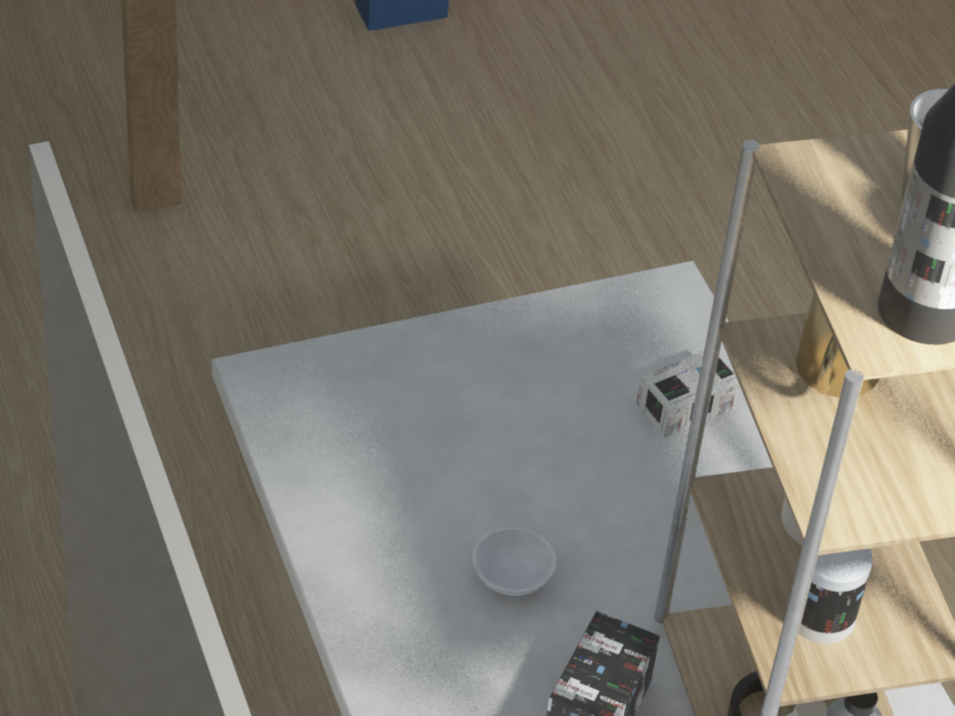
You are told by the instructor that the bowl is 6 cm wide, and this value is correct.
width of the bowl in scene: 6 cm.
